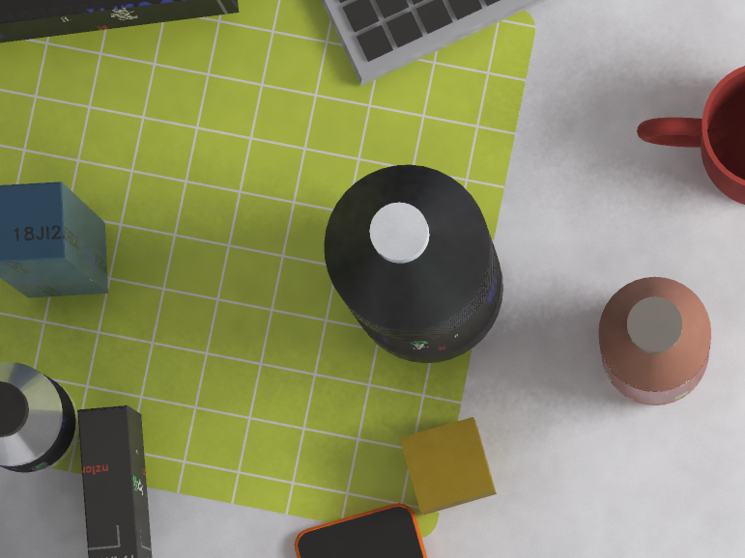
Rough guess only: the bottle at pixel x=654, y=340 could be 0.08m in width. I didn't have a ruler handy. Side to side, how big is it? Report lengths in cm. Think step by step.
Depth ≈ 269.7 cm
Edges: (599, 341), (710, 341)
Apparent size = 710 - 599 = 111 px
Focal length ≈ 4910 px
Actual size = depth * apparent size / focal length = 269.7 * 111 / 4910 = 6.1 cm
